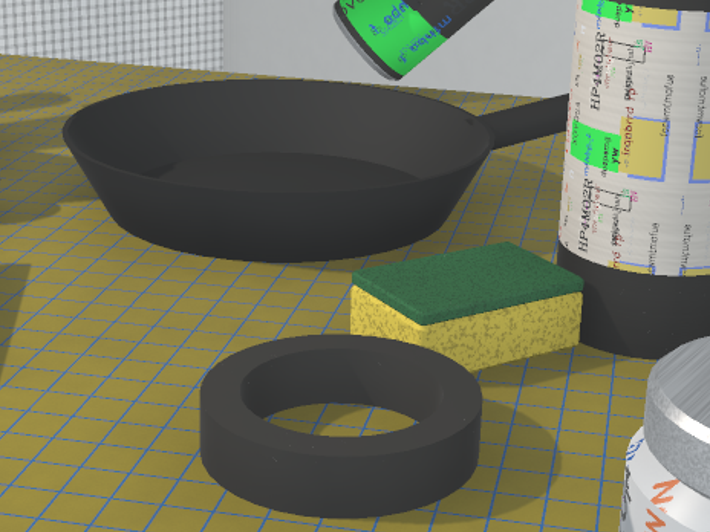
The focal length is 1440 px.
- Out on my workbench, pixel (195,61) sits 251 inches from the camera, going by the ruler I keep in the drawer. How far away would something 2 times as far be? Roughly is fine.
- 502 inches
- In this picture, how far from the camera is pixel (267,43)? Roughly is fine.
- 244 inches
